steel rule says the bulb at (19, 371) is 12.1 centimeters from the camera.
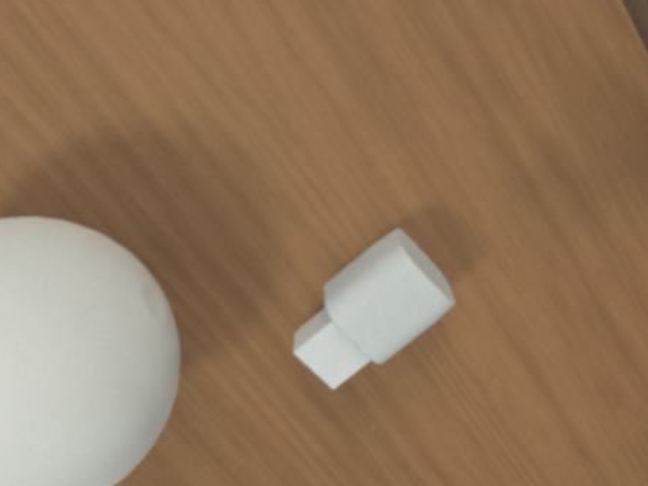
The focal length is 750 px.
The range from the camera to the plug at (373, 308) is 15.7 centimeters.
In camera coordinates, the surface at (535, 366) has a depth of 18.4 centimeters.
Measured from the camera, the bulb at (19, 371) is 12.1 centimeters away.
